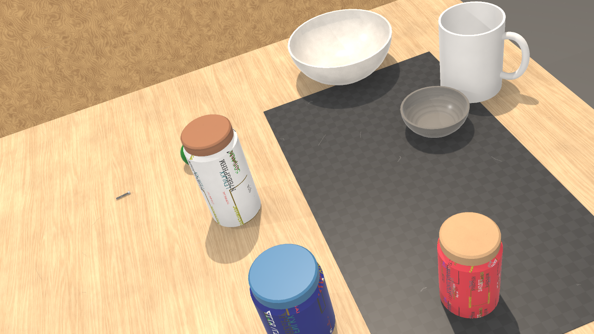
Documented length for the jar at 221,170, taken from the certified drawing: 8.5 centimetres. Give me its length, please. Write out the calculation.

True span = 8.5 cm (your figure)
There's nothing to calculate: the length is 8.5 cm.
